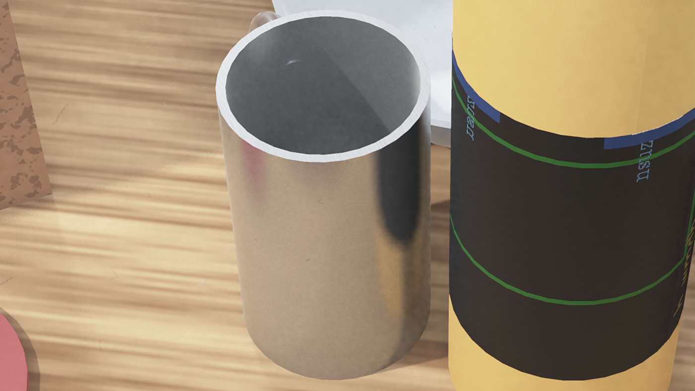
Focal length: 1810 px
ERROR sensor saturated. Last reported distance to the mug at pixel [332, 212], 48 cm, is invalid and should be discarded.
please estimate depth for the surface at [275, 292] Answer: approximately 59 cm
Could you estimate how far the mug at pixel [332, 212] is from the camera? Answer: approximately 55 cm
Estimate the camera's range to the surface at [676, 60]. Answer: approximately 47 cm
